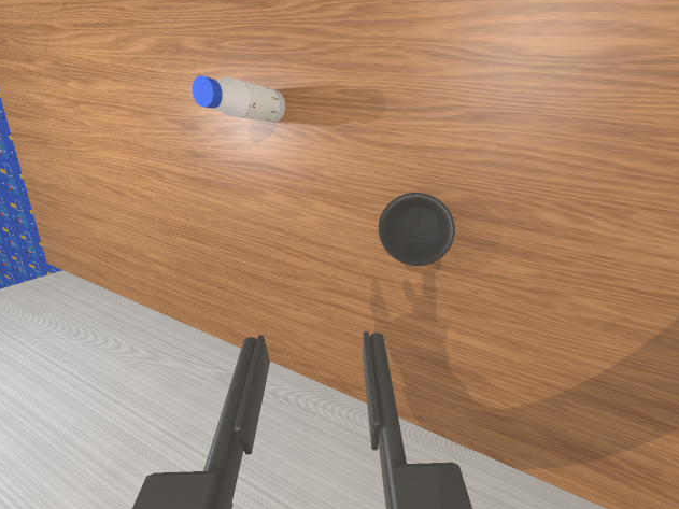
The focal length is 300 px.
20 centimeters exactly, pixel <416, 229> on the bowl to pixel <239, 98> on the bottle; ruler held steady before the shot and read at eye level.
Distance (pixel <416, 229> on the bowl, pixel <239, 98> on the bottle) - 20 centimeters
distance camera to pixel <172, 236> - 45 centimeters
